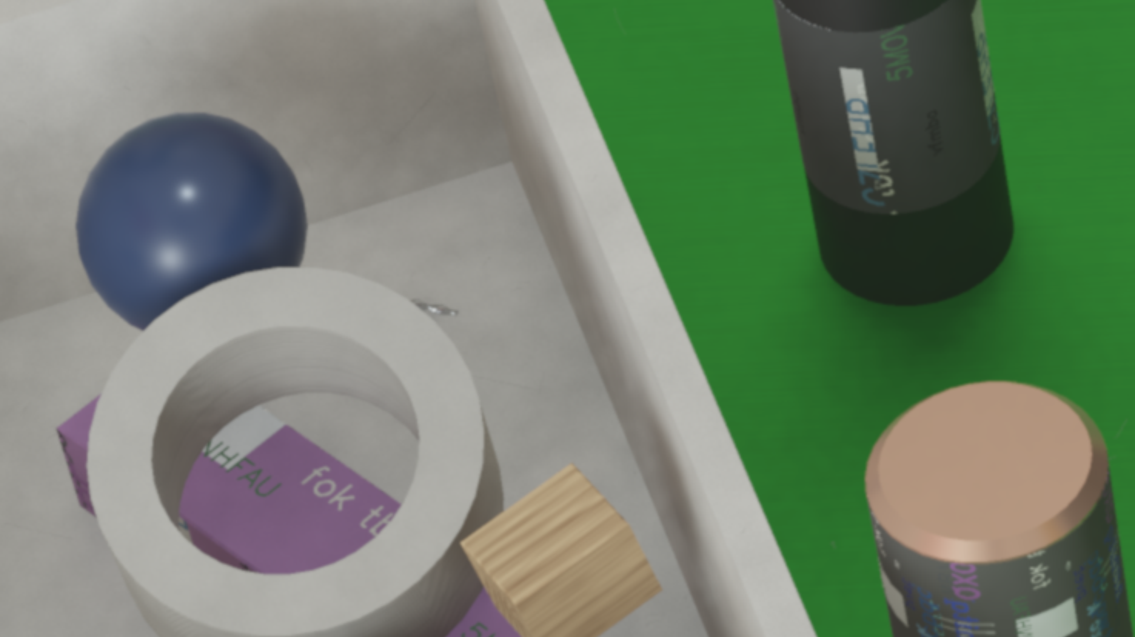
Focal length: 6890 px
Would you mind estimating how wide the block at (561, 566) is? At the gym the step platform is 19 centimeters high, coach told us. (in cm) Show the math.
Distance ~ 188.8 cm
Edge pixels: (499, 611), (625, 520)
Size in pixels = sqrt((625 - 499)**2 + (611 - 520)**2) = 155 px
True size = distance * size in pixels / focal length = 188.8 * 155 / 6890 = 4.2 cm
